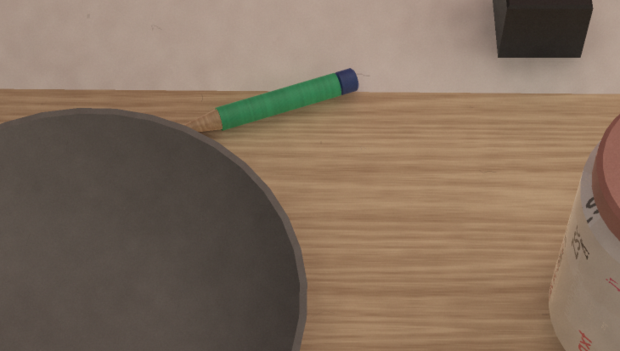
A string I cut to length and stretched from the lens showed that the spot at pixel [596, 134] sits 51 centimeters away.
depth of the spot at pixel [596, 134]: 51 centimeters
